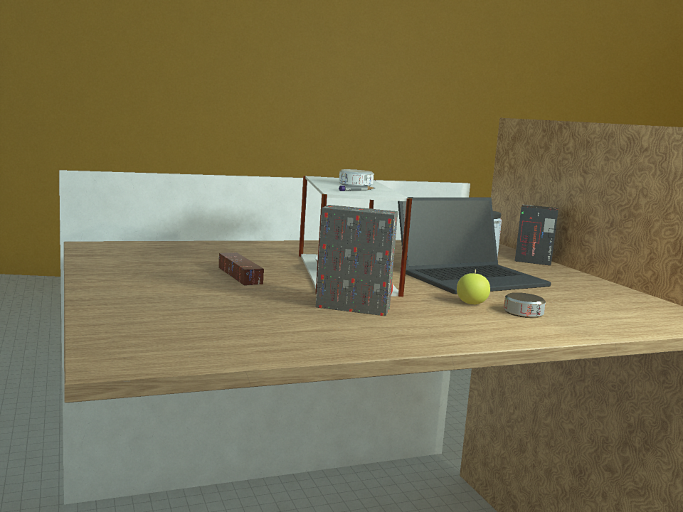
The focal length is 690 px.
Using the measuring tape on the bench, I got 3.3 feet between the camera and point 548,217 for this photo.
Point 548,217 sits 3.3 feet from the camera.
